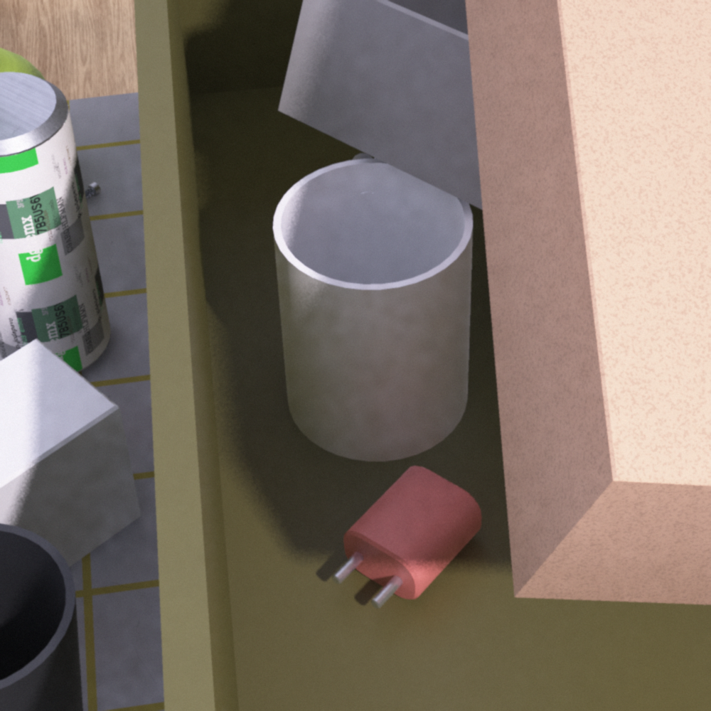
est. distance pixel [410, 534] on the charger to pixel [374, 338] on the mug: 0.08m
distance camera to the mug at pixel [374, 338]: 0.63m
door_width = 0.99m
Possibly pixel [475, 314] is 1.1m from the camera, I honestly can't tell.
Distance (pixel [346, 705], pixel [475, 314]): 0.21m
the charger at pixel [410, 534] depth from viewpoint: 0.62m
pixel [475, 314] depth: 0.74m
